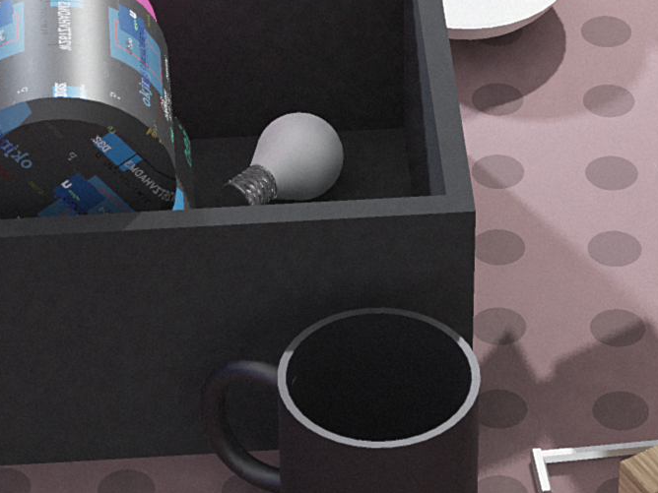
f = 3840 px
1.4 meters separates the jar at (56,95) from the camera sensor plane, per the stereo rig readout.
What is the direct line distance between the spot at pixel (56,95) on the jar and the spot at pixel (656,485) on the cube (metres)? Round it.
0.3 meters
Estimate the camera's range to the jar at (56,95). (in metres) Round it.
1.4 meters
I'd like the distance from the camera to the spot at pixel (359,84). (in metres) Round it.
1.6 meters
